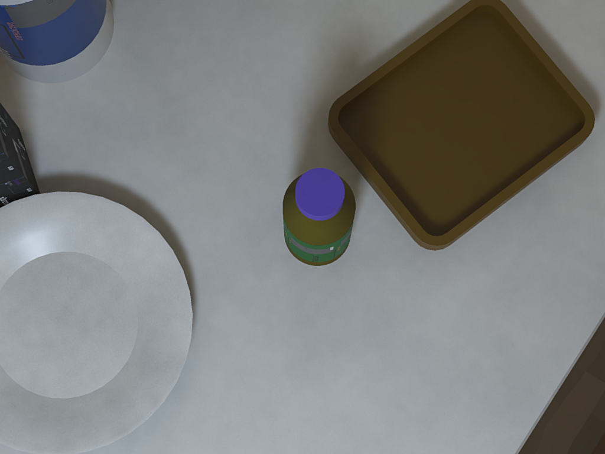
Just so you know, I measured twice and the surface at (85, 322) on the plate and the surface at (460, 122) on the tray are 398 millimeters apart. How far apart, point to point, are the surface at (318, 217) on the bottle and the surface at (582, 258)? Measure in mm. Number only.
299
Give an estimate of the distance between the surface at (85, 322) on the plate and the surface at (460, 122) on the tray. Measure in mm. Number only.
398
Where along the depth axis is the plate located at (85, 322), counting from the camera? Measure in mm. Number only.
1266
